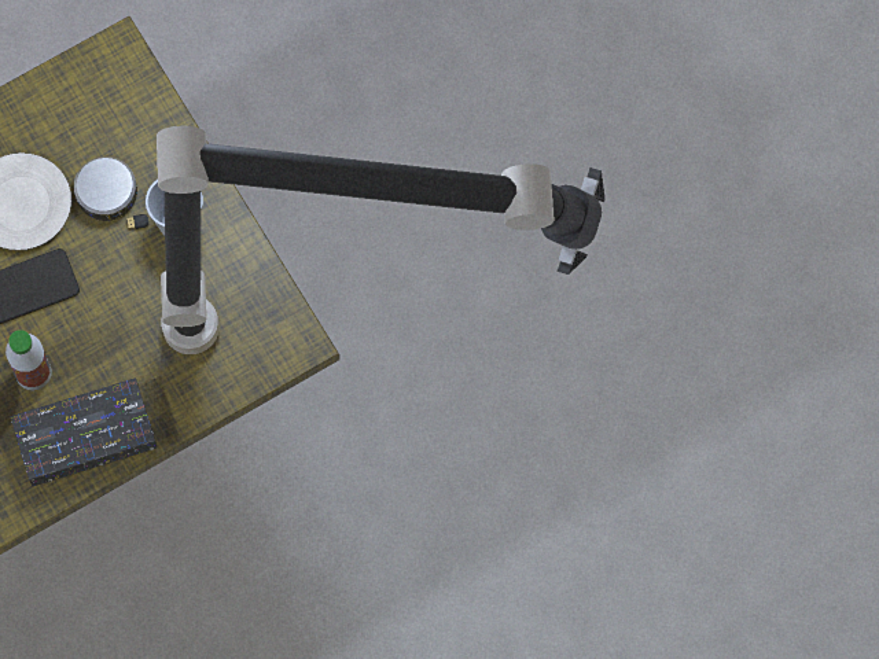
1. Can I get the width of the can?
Approx. 0.3 feet.
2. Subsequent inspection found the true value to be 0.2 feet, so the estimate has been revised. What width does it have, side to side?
0.2 feet.
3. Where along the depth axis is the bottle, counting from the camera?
Approx. 10.3 feet.
